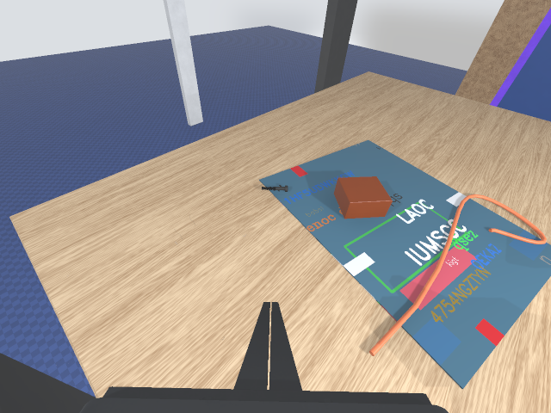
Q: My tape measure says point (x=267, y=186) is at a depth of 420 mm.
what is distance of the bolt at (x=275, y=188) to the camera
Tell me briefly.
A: The depth is 407 mm.
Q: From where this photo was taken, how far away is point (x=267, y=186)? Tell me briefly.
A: The camera is 420 mm from point (x=267, y=186).
